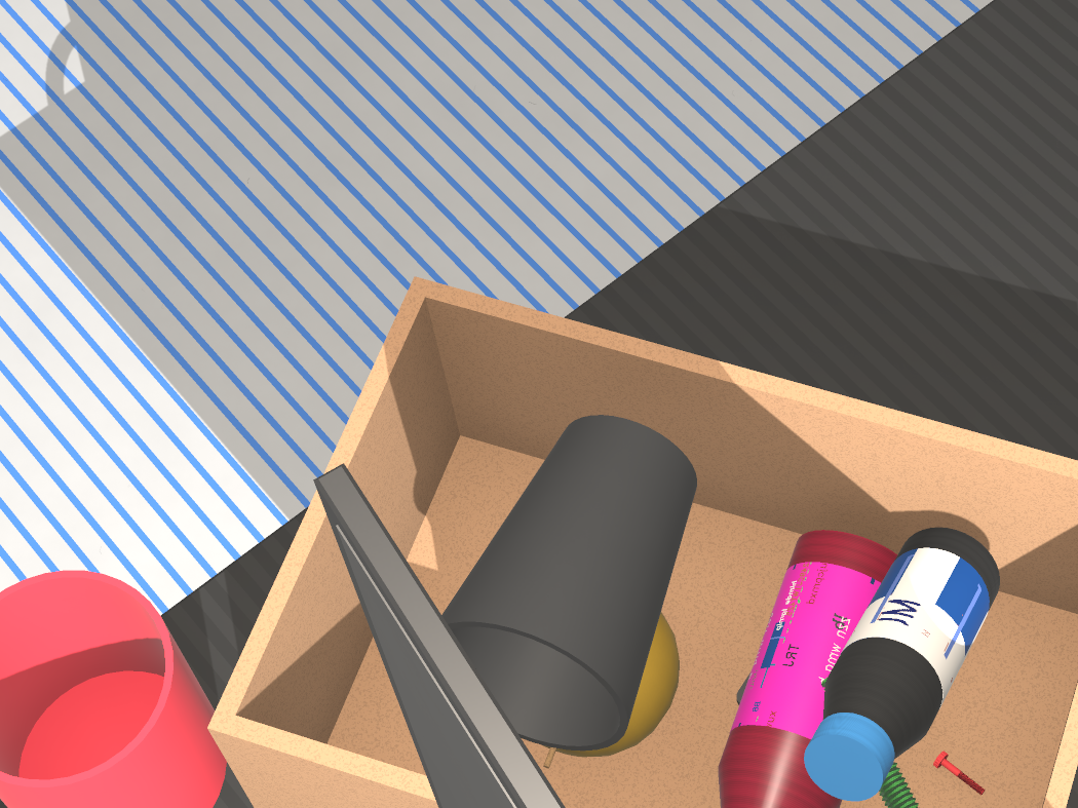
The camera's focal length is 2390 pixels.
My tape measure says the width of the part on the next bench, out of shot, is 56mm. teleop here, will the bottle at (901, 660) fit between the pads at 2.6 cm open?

Nope

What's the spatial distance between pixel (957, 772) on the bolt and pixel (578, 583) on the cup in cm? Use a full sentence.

The Euclidean distance from pixel (957, 772) on the bolt to pixel (578, 583) on the cup measures 20.2 cm.

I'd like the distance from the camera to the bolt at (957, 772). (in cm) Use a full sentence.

The distance from the camera to the bolt at (957, 772) is 96 cm.

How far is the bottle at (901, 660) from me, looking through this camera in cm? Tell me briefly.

The depth of the bottle at (901, 660) is 87.5 cm.

